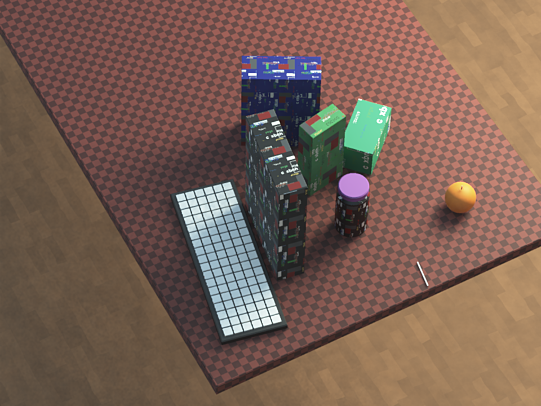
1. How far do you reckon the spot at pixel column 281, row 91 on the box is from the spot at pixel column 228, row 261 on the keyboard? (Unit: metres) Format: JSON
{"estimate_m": 0.35}
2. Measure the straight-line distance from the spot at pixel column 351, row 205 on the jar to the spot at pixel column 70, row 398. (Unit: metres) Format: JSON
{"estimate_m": 1.07}
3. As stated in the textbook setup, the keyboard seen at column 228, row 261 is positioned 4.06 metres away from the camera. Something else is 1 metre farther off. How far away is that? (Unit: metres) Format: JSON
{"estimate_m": 5.06}
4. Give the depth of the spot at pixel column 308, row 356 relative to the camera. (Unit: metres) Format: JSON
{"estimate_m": 4.86}
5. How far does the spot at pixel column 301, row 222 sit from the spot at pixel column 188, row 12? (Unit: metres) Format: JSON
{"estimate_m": 0.72}
